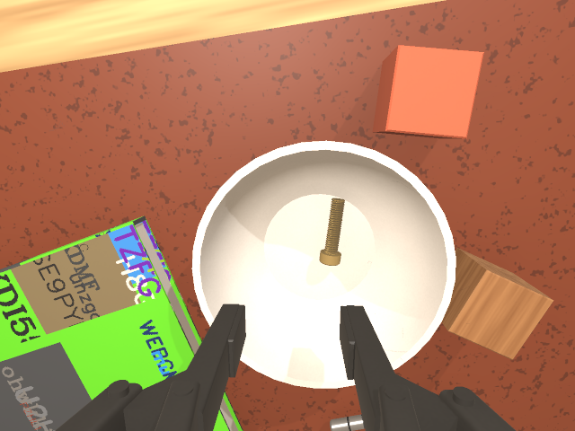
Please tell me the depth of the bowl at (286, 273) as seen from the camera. 164 mm
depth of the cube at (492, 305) 136 mm
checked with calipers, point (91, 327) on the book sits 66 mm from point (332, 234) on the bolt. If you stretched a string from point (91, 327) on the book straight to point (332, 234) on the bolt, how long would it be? 66 mm
